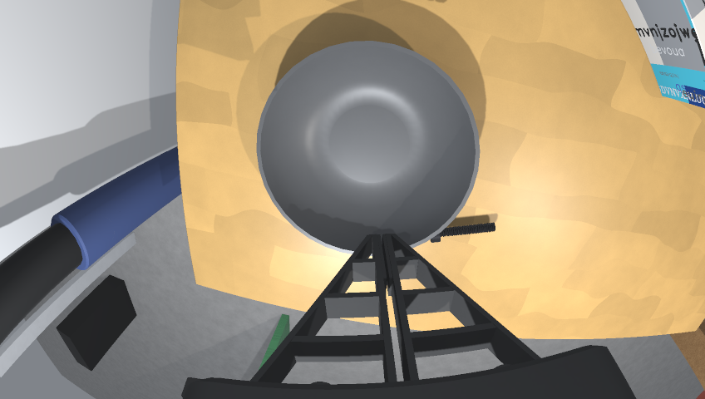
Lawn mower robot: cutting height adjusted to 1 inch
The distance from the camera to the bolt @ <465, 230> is 10 inches.
